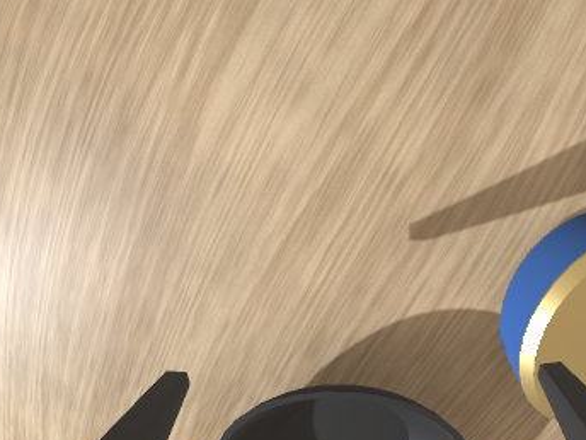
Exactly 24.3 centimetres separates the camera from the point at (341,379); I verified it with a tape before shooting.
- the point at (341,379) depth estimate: 24.3 centimetres.
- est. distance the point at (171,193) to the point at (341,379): 14.2 centimetres.
